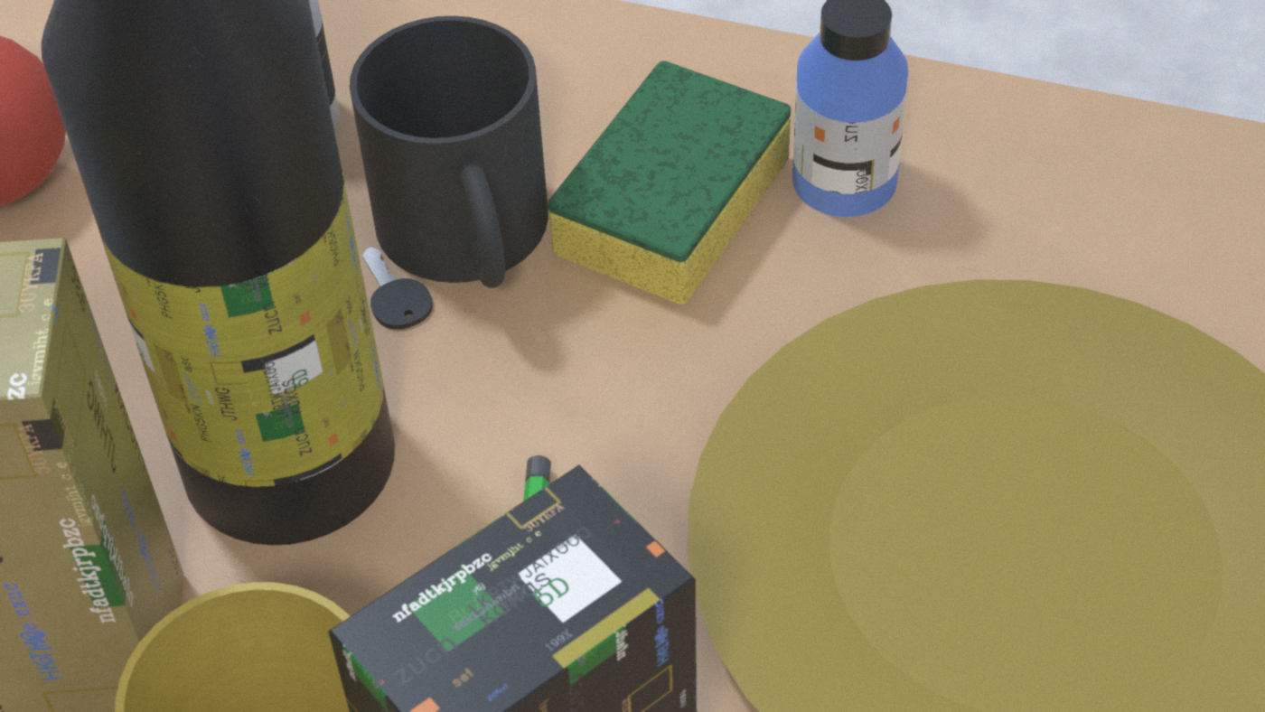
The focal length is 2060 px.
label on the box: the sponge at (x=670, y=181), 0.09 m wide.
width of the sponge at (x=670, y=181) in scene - 0.09 m.
